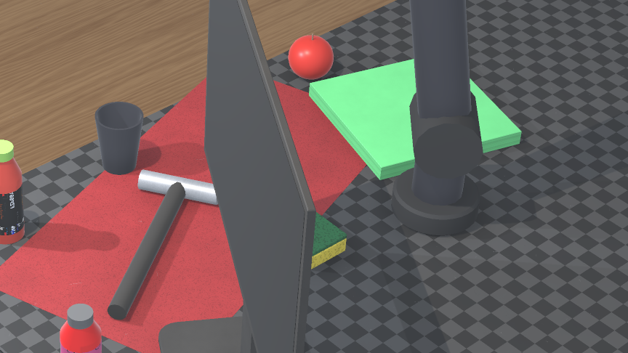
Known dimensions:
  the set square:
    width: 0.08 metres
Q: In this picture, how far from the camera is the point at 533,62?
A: 2.63 metres
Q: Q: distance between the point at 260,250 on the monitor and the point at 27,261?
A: 0.5 metres
